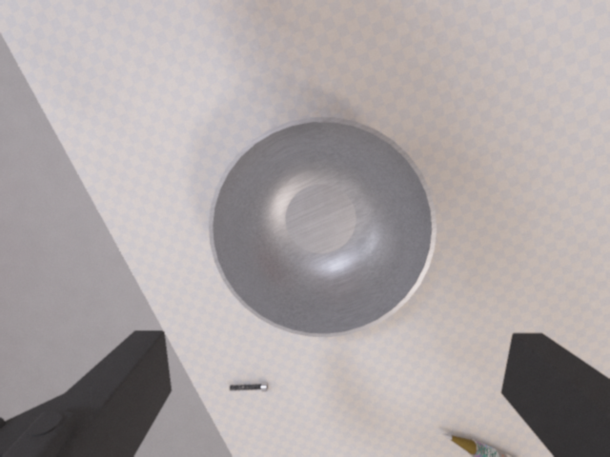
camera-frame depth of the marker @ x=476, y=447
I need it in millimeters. 298 mm or so.
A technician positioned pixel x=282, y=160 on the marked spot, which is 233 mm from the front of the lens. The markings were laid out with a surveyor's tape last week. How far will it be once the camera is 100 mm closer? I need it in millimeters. That would be 133 mm.
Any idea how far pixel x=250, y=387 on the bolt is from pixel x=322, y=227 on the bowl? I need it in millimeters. Straight line: 184 mm.
